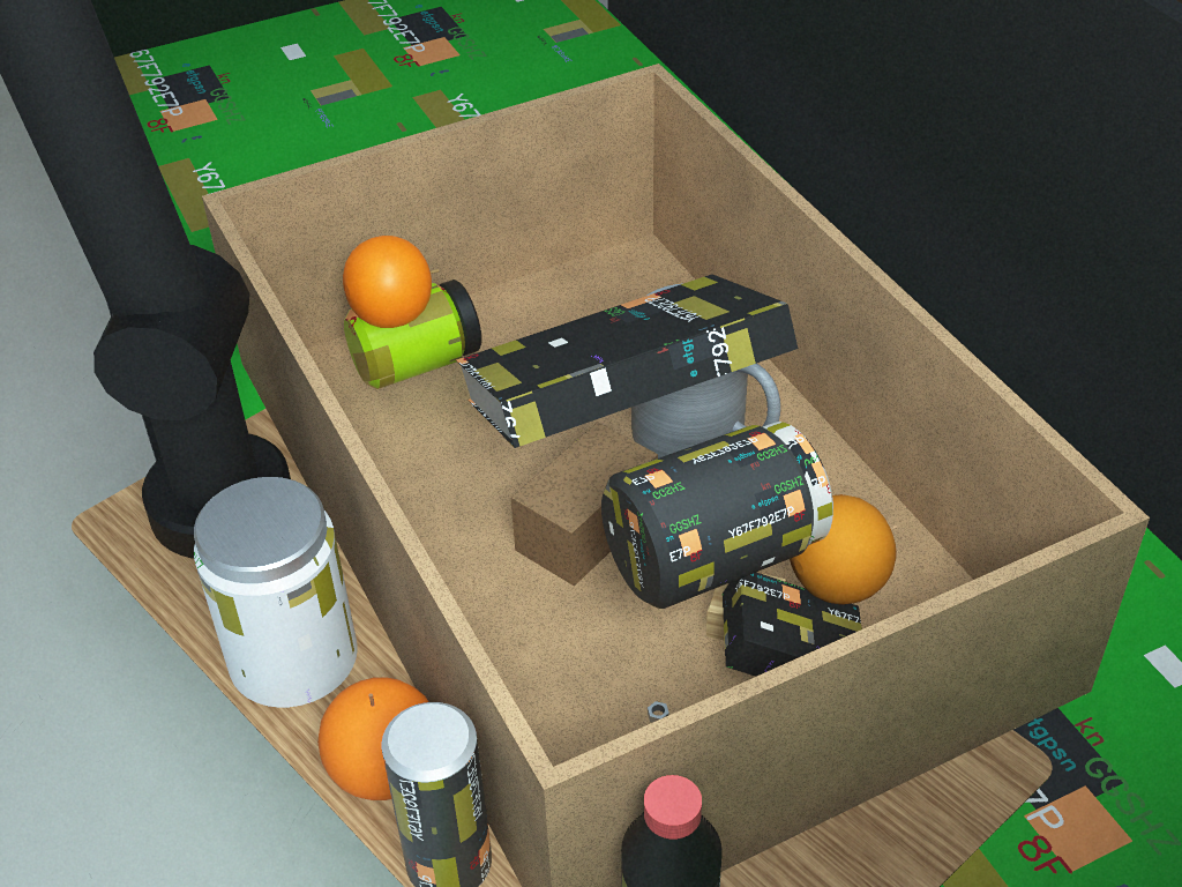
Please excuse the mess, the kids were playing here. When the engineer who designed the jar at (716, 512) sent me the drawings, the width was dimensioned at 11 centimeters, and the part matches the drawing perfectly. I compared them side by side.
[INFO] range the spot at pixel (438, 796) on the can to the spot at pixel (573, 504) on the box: 37 centimeters
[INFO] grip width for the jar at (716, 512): 11 centimeters
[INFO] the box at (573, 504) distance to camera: 140 centimeters
